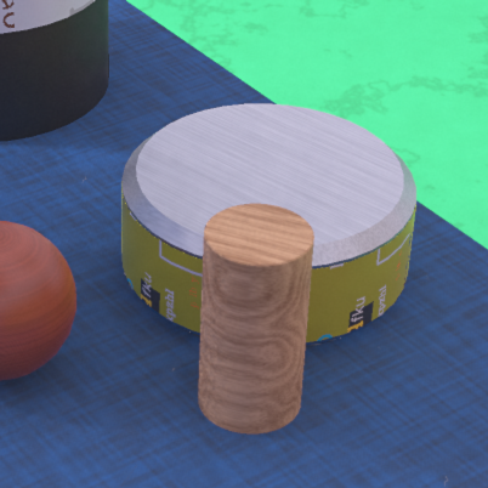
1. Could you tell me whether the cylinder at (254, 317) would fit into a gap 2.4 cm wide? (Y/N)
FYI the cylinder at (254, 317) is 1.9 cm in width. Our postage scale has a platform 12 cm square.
Y
